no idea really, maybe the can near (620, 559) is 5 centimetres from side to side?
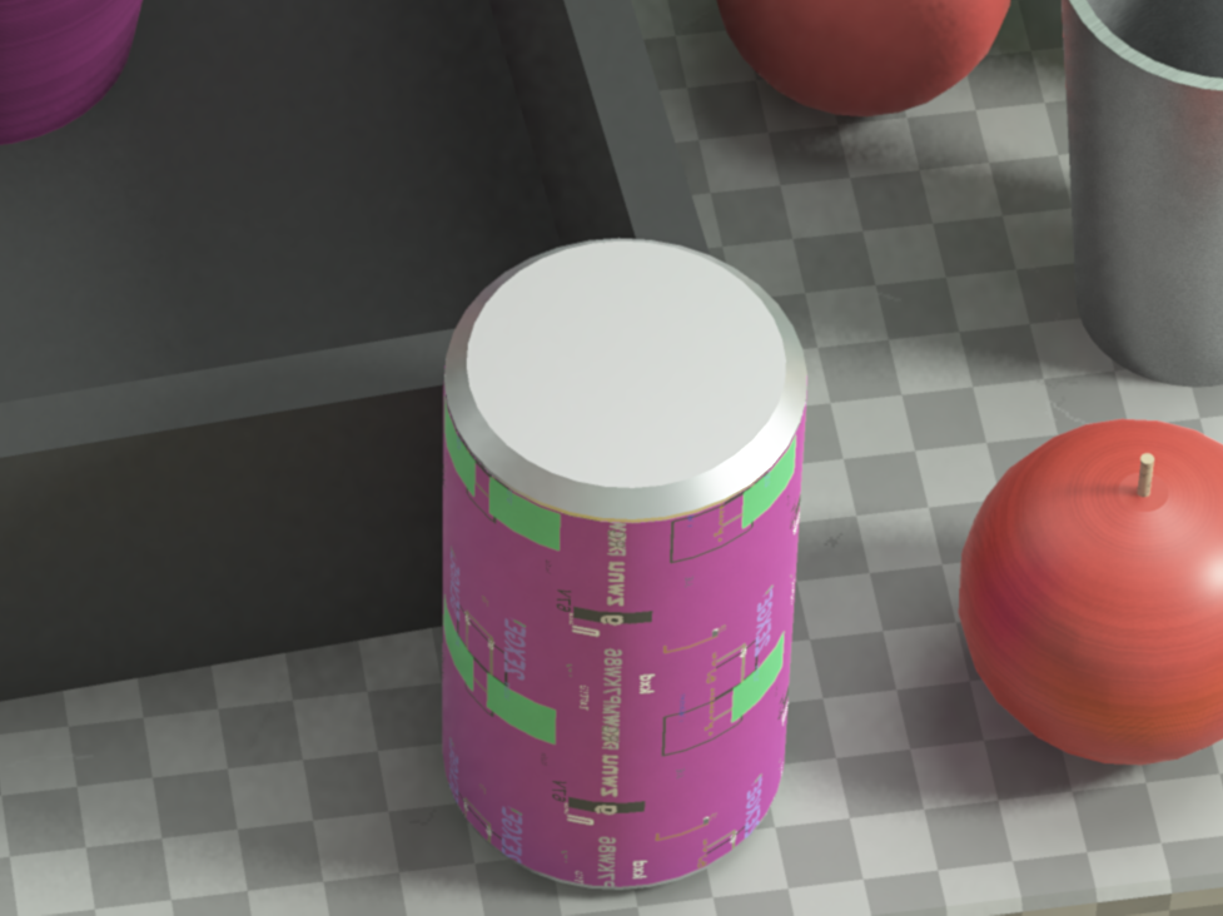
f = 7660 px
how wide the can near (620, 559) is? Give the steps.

Distance from the camera ≈ 141.7 cm
Opposite edges: (443, 557), (796, 570)
Size in the image = √((796 - 443)² + (570 - 557)²) = 353 px
Real size = distance from the camera × size in the image / focal length = 141.7 × 353 / 7660 = 6.5 cm
